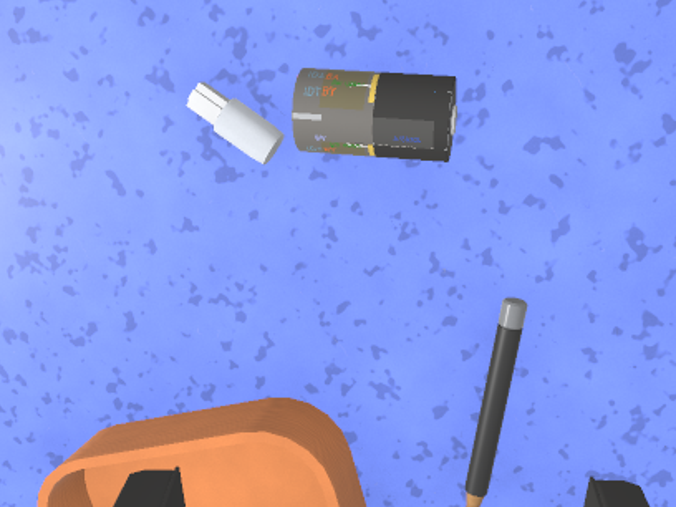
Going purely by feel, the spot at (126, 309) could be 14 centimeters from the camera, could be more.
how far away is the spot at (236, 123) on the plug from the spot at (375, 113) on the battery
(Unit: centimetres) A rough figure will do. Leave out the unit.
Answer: 7
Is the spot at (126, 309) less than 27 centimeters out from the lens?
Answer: No
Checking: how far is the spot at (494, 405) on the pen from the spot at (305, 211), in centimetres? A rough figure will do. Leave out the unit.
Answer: 12
